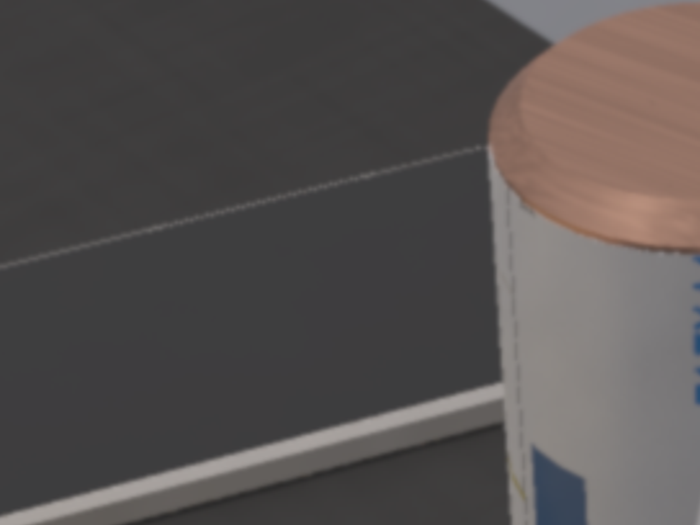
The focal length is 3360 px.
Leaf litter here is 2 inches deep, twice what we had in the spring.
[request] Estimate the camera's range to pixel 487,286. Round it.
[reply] 24 inches
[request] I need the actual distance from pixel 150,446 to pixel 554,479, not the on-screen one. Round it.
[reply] 6 inches
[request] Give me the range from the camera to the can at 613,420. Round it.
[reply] 16 inches
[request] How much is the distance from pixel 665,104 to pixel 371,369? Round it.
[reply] 7 inches
